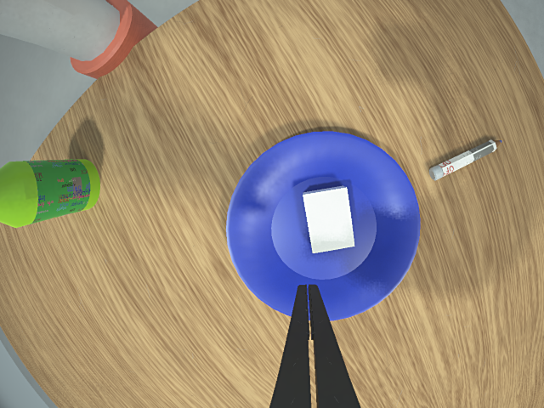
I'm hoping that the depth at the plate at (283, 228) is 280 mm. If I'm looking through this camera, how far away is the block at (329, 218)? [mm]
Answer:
184 mm
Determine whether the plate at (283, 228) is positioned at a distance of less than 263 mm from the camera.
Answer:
yes
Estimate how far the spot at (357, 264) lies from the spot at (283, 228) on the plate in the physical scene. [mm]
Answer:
69 mm
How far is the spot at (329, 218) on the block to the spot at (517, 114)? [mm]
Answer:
226 mm
